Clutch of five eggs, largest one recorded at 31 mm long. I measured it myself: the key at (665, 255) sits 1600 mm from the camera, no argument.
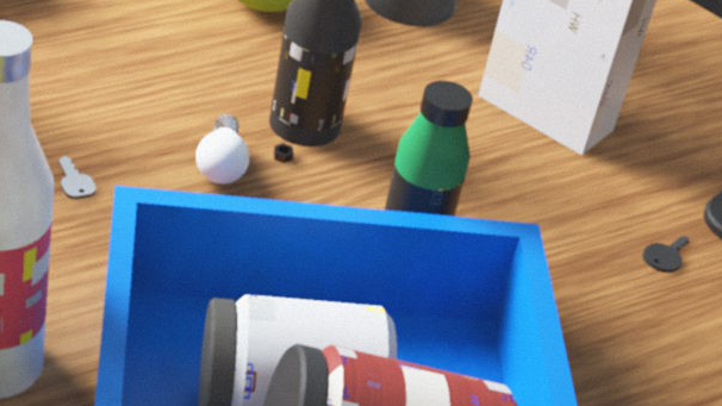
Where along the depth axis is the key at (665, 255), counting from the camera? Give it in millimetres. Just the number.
1600
